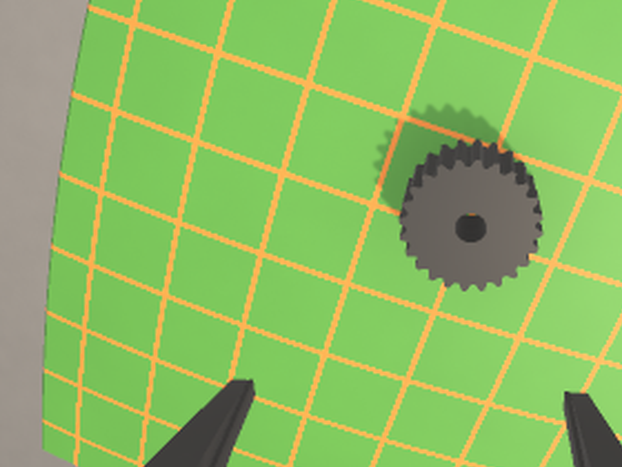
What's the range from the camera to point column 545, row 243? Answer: about 24.8 cm
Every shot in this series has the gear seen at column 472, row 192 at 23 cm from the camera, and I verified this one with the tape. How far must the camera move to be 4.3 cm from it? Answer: 18.7 cm
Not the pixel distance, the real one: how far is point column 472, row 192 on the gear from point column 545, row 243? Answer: about 4.6 cm
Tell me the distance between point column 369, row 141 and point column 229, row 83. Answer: about 5.5 cm
